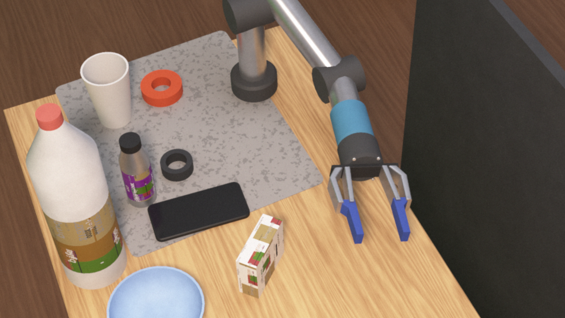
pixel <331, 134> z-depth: 4.9 ft
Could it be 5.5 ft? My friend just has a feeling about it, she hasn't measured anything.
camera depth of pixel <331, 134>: 4.9 ft
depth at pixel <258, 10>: 4.7 ft
